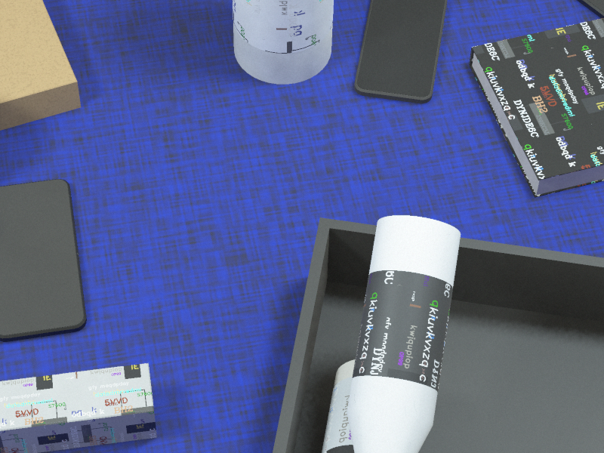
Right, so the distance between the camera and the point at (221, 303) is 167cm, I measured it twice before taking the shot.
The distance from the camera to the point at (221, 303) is 167cm.
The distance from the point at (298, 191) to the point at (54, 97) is 29cm.
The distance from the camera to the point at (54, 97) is 180cm.
